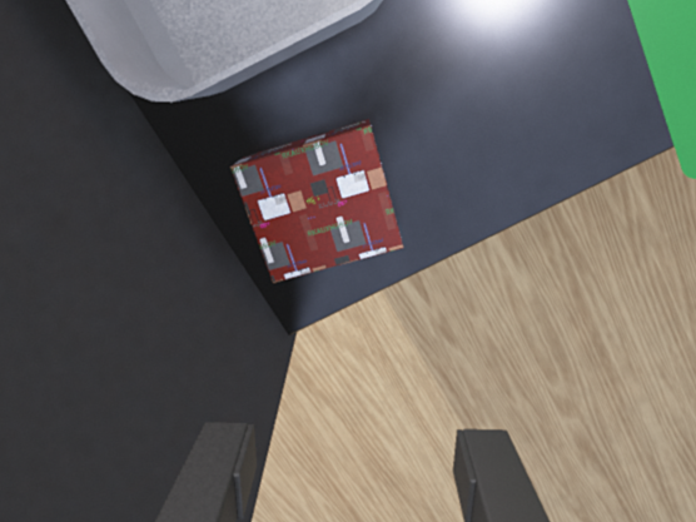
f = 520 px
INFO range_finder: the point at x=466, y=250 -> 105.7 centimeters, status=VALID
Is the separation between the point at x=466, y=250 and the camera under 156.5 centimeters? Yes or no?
yes
